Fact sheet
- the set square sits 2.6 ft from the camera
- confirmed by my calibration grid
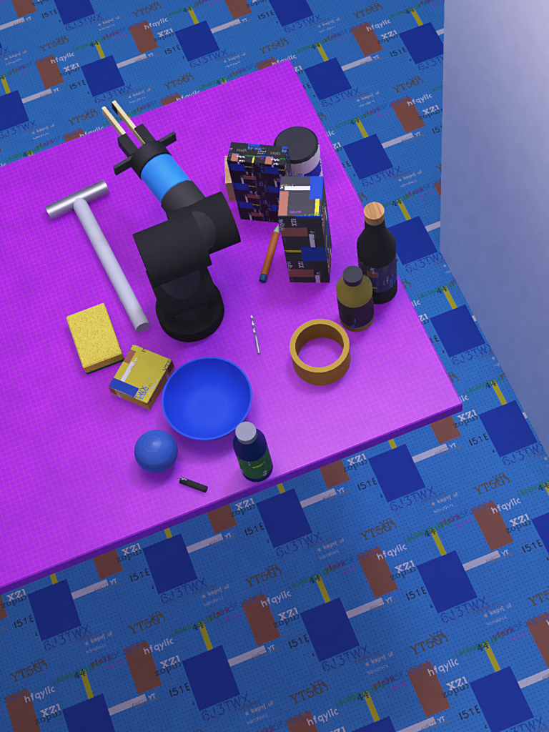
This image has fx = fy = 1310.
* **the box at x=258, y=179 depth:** 6.8 ft
